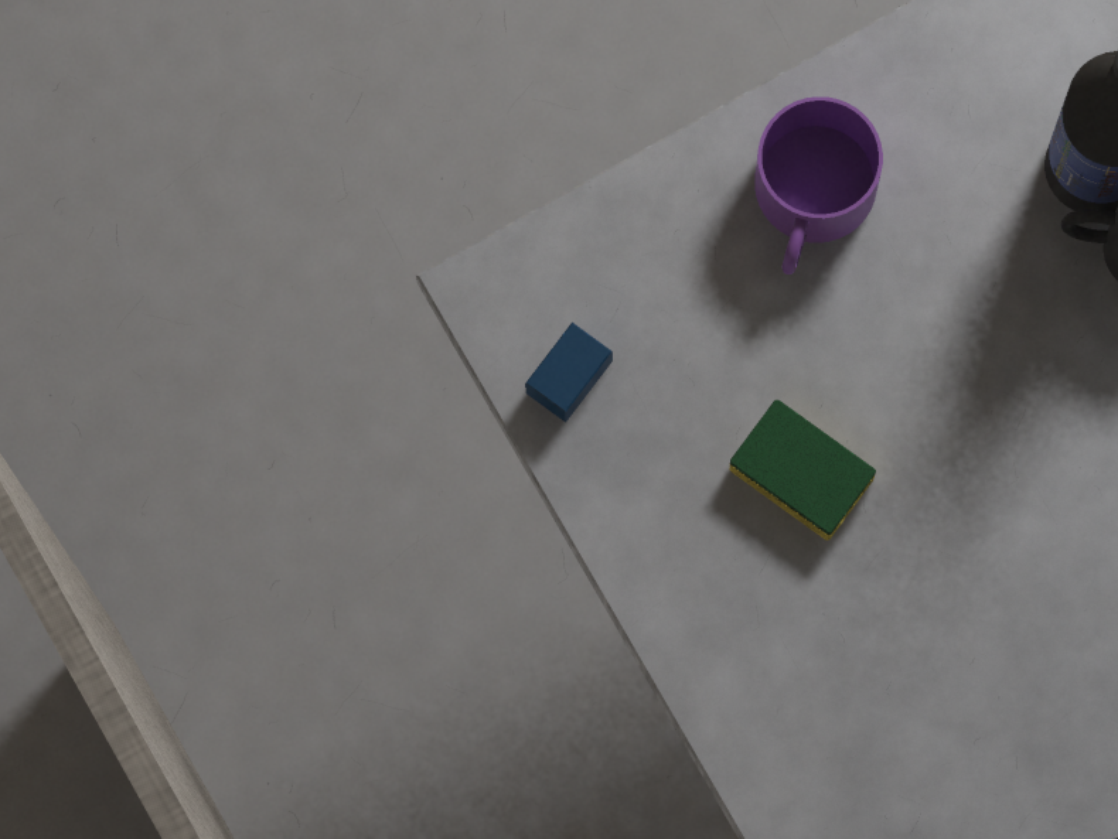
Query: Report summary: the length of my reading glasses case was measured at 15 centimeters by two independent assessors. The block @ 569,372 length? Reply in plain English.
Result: The span of the block @ 569,372 along its longest direction is 6 centimeters.
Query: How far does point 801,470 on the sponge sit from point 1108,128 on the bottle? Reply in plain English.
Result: The vector from point 1108,128 on the bottle to point 801,470 on the sponge has a length of 35 centimeters.
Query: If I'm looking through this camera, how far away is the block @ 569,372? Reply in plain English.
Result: The distance from the camera to the block @ 569,372 is 357 centimeters.
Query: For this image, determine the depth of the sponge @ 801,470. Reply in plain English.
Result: Relative to the camera, the sponge @ 801,470 sits at a depth of 356 centimeters.
